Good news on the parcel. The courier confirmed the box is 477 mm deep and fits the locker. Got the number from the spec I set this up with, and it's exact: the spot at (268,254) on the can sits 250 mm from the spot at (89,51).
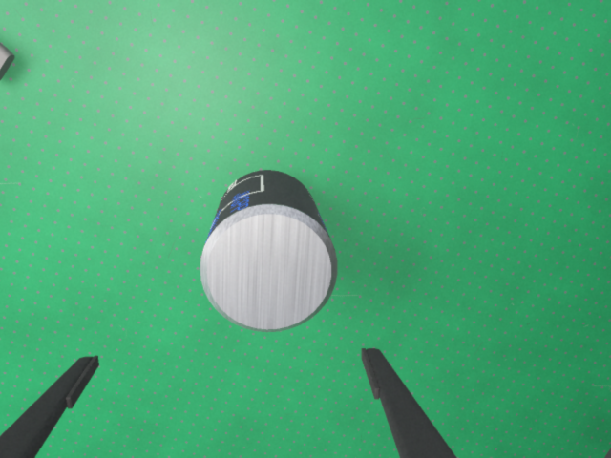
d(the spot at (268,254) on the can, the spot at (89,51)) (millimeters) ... 250
